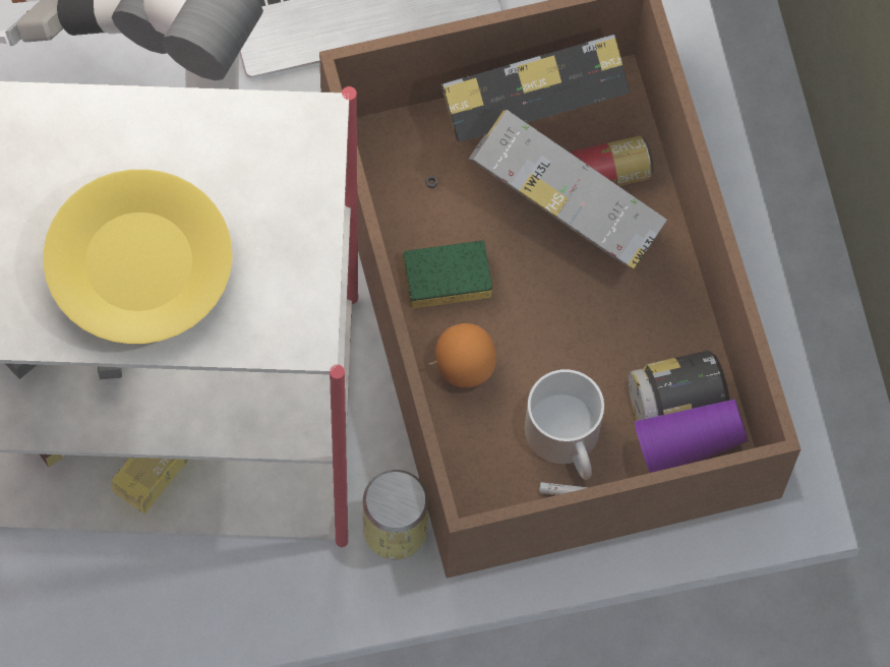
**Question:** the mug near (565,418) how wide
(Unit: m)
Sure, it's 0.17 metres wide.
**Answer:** 0.17

